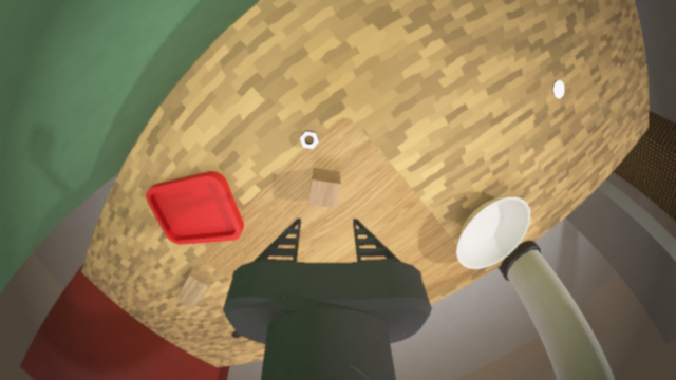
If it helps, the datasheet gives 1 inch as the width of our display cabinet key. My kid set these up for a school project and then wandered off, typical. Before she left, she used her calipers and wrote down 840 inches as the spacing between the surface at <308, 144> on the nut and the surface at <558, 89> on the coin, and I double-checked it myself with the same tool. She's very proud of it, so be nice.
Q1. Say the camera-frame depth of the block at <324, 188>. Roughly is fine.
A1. I'd say 10 inches.

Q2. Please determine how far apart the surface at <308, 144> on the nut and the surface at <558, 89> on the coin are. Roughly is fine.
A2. Roughly 13 inches. The 840 inches figure must have the wrong number or unit.

